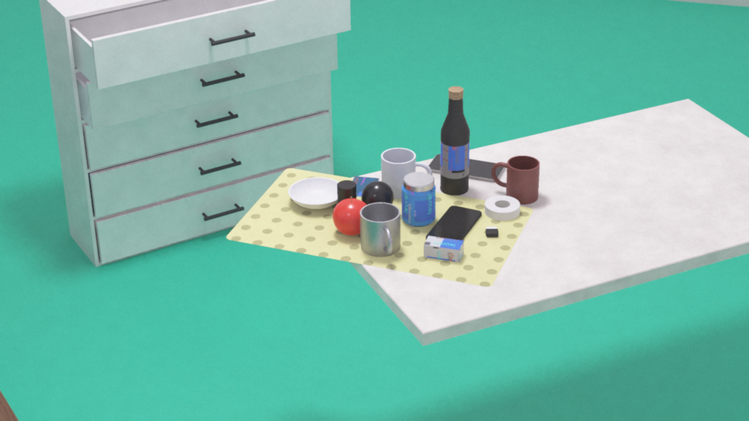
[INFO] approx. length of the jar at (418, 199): 11 cm
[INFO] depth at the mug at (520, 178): 304 cm
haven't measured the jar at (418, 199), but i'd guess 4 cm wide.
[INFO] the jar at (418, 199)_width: 7 cm
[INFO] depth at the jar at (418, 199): 295 cm
